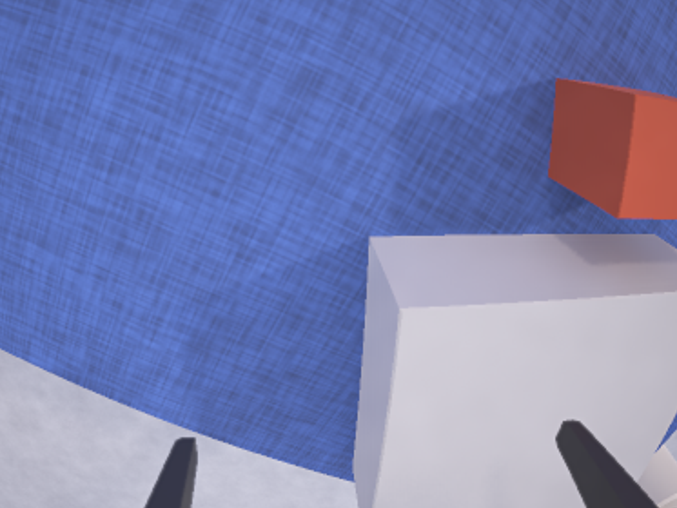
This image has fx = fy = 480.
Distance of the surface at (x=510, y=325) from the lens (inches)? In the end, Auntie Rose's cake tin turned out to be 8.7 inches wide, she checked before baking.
5.7
